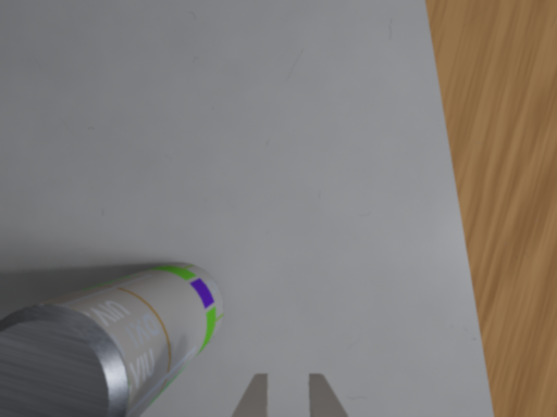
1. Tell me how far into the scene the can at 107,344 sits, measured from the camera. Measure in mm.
138 mm
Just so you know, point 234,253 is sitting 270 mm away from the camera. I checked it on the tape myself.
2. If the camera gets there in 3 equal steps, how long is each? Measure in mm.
90 mm
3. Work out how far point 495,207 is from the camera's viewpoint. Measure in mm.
255 mm
